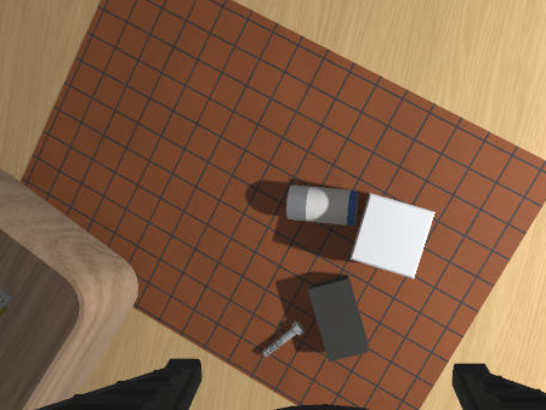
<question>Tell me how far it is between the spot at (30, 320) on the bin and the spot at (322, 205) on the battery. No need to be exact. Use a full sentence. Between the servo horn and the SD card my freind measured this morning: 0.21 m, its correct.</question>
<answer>A string stretched from the spot at (30, 320) on the bin to the spot at (322, 205) on the battery would measure 0.27 m.</answer>
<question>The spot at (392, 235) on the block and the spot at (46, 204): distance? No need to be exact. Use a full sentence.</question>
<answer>The spot at (392, 235) on the block and the spot at (46, 204) are 0.29 m apart.</answer>
